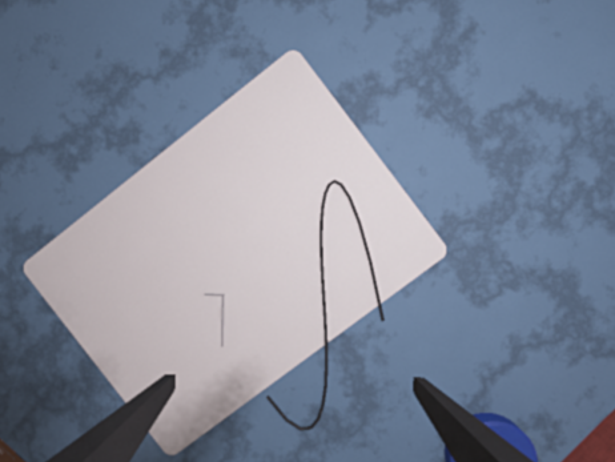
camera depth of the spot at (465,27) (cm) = 38.6
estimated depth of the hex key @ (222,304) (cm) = 39.5
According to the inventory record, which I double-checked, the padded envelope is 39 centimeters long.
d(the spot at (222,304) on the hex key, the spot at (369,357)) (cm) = 17
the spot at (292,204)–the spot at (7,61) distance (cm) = 34.7
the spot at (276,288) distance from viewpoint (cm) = 39.7
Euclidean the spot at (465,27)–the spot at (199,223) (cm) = 34.7
